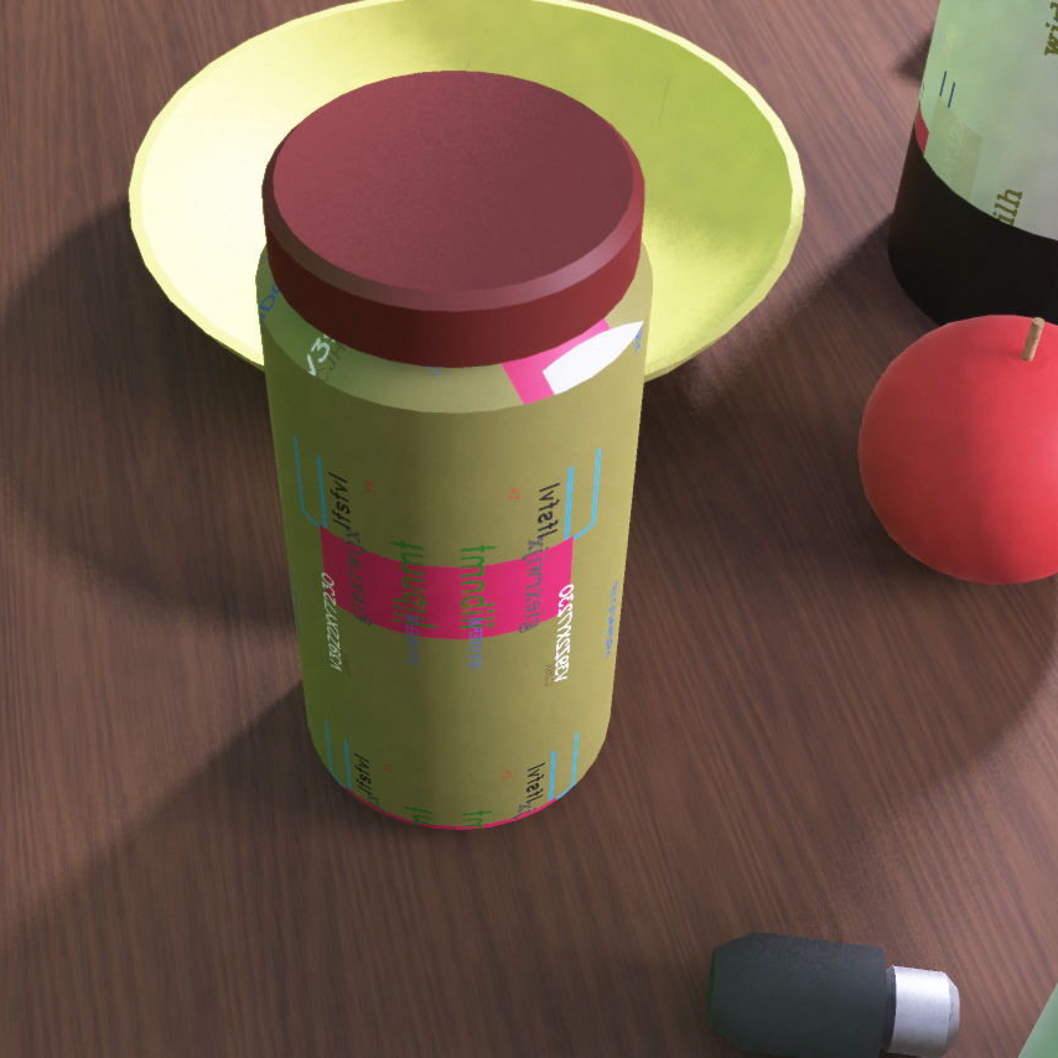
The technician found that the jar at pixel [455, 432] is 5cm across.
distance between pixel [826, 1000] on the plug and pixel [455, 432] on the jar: 10cm
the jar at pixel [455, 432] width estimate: 5cm
